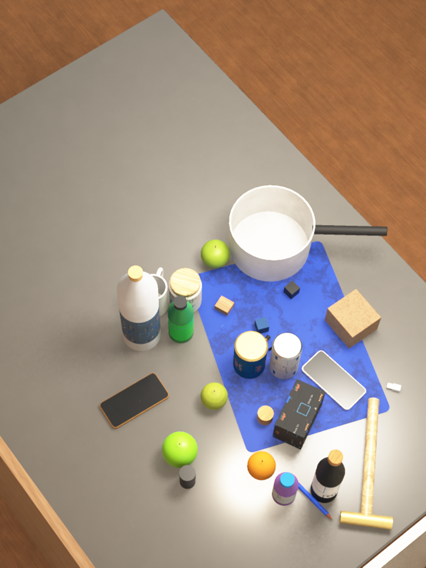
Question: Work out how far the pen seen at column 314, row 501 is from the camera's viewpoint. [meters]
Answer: approximately 2.41 m

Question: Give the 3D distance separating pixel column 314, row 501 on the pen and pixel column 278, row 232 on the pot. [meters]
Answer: approximately 0.67 m

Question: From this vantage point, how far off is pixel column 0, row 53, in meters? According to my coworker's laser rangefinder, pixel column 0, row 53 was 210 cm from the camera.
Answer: 2.1 m

